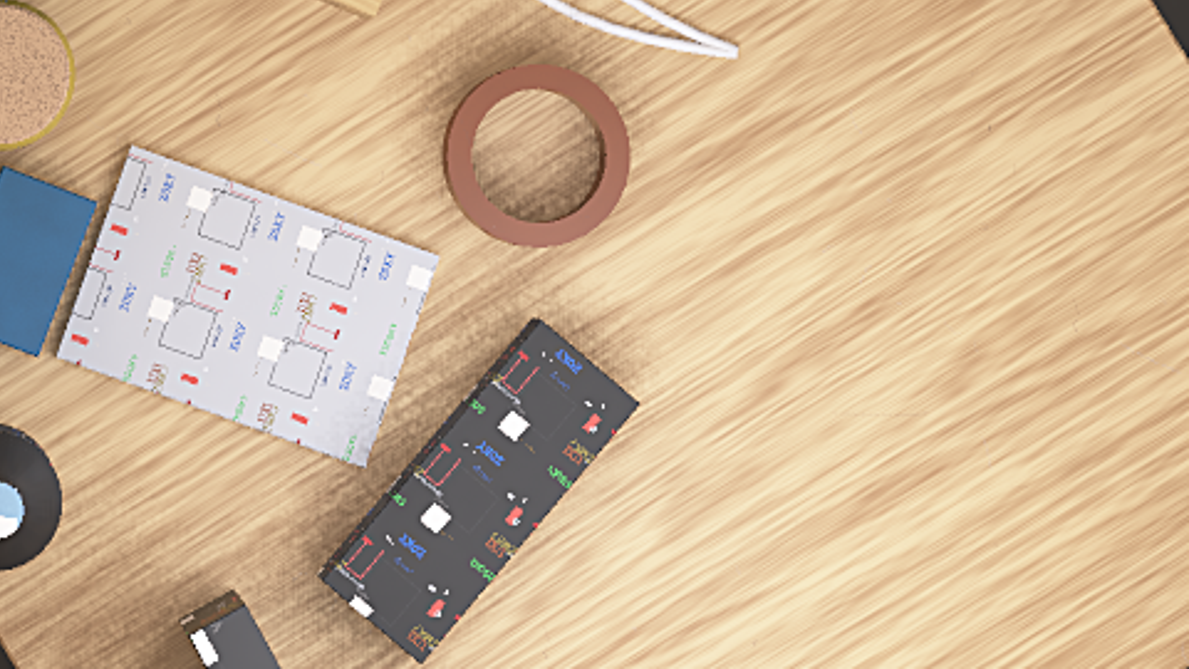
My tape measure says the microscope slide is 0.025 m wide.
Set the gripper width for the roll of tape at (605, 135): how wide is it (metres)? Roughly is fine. 0.1 m
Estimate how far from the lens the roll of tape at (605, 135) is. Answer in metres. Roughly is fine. 4.6 m
